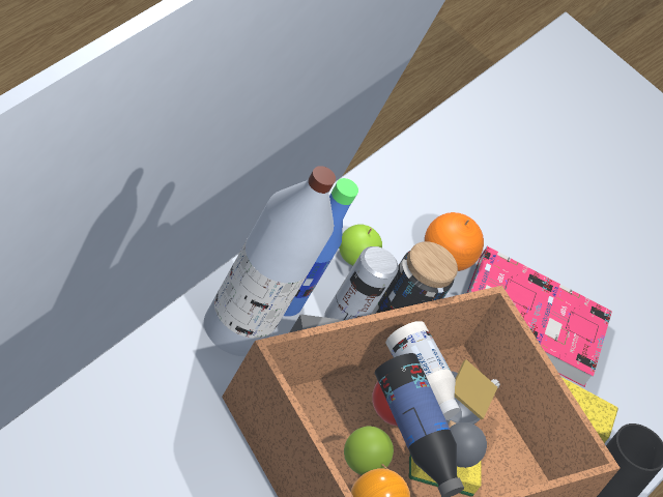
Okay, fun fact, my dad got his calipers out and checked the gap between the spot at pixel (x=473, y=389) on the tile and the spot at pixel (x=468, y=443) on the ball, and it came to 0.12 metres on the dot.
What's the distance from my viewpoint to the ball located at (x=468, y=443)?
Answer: 2.22 metres
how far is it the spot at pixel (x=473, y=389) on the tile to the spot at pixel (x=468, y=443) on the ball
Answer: 0.12 metres
